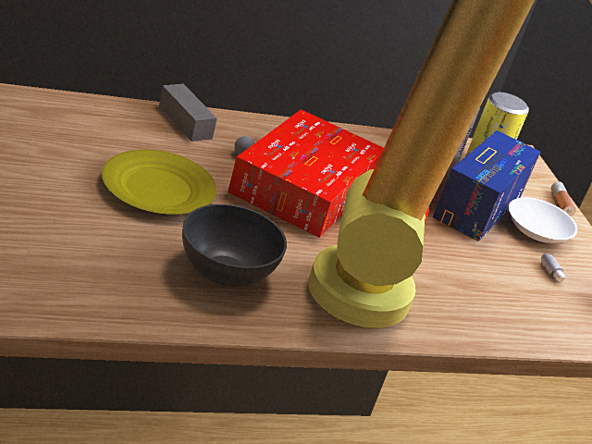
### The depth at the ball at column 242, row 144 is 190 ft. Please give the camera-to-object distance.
About 4.7 ft, going by the photo. Is 190 ft a typo?

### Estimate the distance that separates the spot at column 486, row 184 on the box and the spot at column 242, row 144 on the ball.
Around 1.2 ft

